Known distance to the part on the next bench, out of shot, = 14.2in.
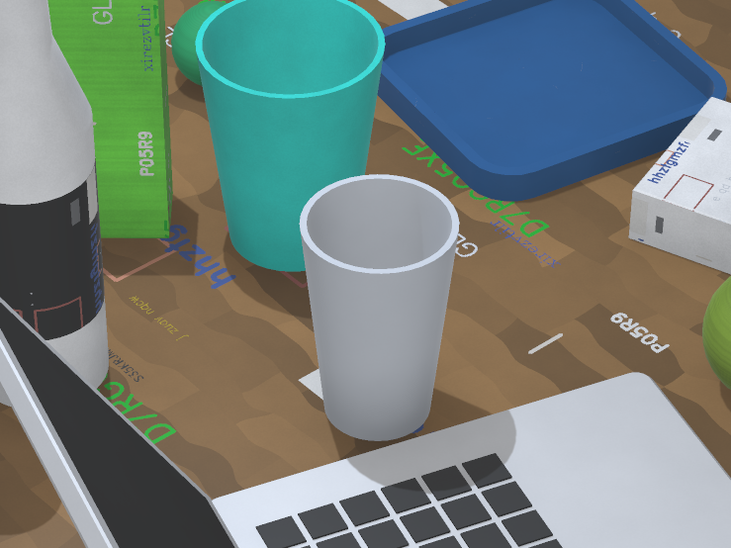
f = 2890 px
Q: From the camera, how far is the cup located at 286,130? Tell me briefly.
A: The depth of the cup located at 286,130 is 50.6in.
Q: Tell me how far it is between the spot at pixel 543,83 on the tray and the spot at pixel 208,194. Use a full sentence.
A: As the crow flies, the spot at pixel 543,83 on the tray to the spot at pixel 208,194 is 7.4in.
